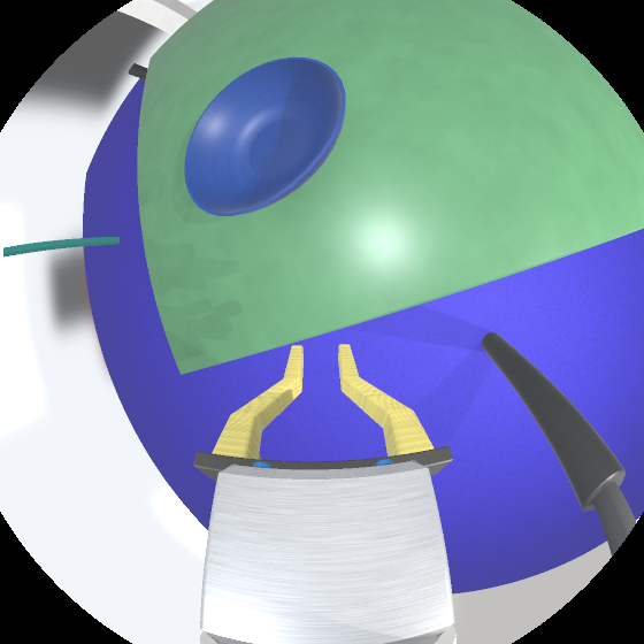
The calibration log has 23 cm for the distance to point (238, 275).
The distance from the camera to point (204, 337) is 27 cm.
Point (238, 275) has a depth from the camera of 23 cm.
